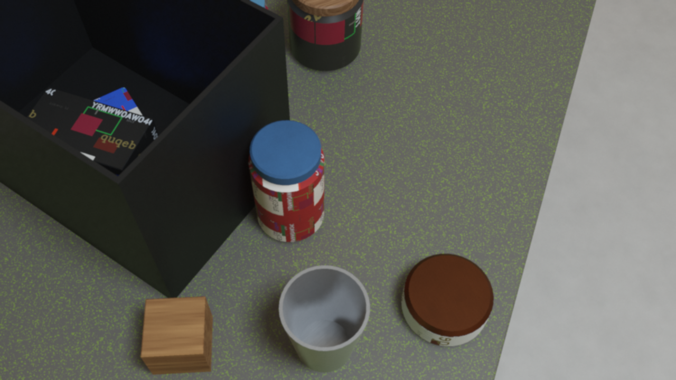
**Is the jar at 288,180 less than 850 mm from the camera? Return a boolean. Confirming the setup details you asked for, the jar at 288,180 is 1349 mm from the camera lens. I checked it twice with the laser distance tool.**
false

